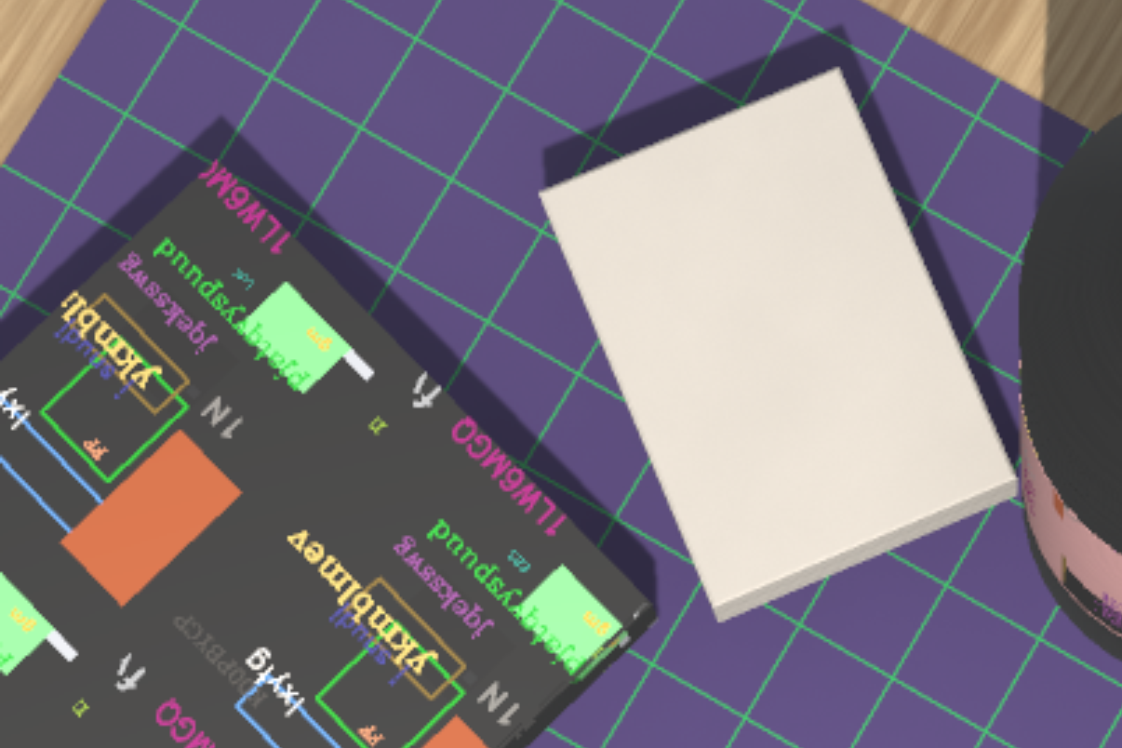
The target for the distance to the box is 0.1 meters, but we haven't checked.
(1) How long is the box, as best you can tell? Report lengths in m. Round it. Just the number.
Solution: 0.1
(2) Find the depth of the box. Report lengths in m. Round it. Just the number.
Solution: 1.4
